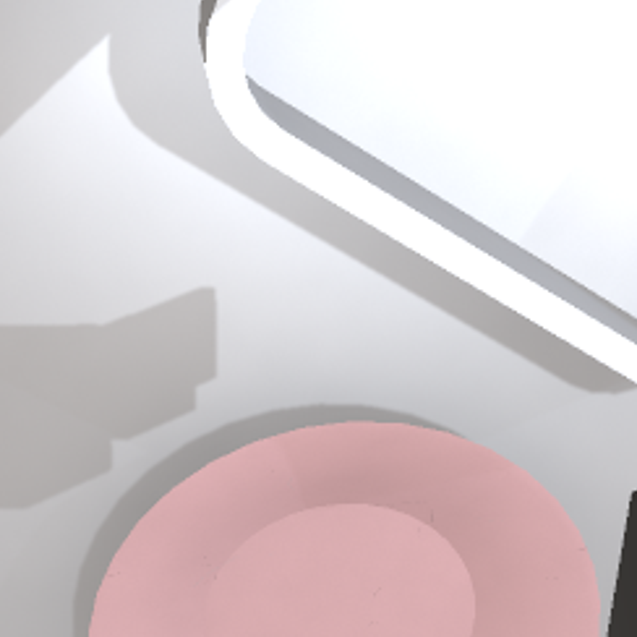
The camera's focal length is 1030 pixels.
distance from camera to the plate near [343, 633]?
0.292 m
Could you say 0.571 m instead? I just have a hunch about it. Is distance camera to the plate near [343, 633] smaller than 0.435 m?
Yes
